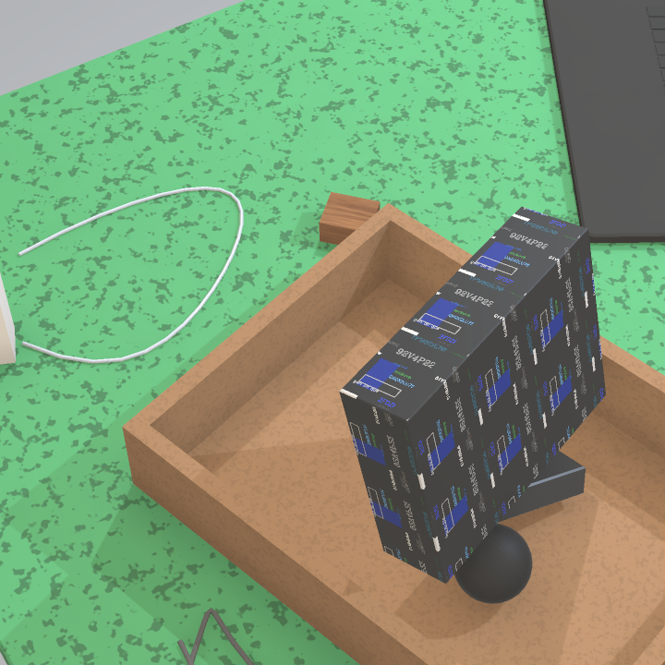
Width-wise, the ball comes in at 2.1 inches.
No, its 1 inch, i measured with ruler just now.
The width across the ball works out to 1 inch.
